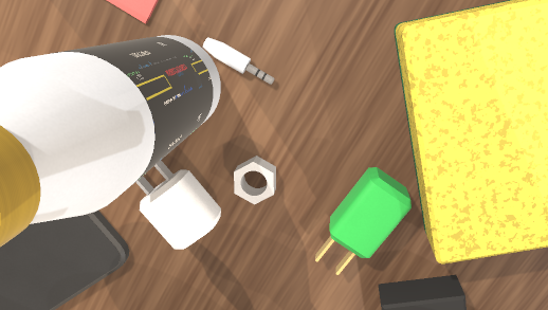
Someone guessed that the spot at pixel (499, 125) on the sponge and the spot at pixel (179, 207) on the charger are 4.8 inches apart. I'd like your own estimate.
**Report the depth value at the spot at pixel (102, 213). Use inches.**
Roughly 10.3 inches.

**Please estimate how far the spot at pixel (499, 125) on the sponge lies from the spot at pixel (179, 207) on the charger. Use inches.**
Roughly 5.8 inches.

